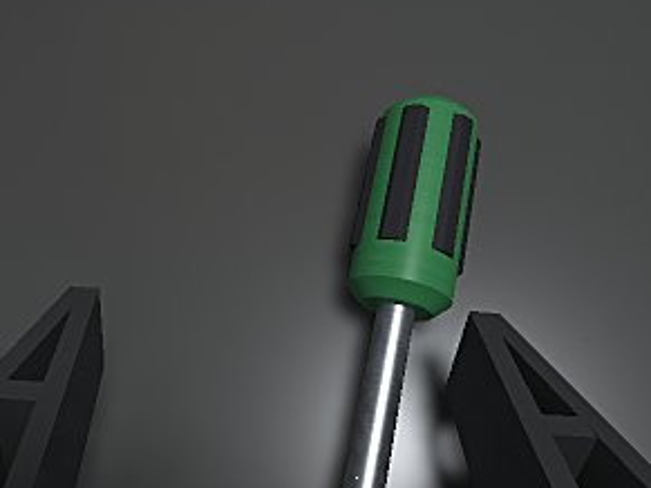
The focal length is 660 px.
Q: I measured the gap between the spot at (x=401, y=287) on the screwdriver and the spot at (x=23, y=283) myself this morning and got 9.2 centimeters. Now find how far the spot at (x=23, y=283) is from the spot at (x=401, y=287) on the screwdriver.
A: 9.2 centimeters, going by the figure you gave.
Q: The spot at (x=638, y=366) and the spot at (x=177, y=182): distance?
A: It comes to 11.2 centimeters.
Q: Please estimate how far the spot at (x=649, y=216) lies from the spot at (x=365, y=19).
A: It comes to 8.6 centimeters.
